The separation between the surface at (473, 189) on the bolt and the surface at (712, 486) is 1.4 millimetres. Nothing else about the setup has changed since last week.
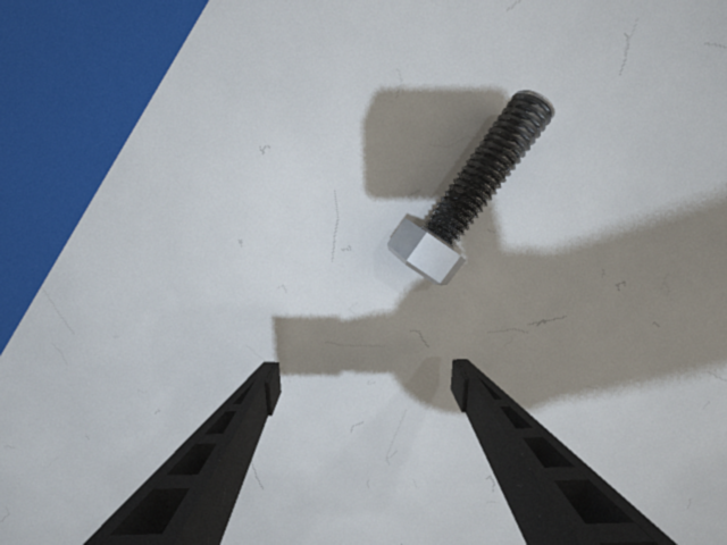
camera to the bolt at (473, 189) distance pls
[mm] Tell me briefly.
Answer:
108 millimetres from the camera.
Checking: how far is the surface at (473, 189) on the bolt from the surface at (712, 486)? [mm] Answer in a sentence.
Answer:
Roughly 203 millimetres. The 1.4 millimetres figure must have the wrong number or unit.
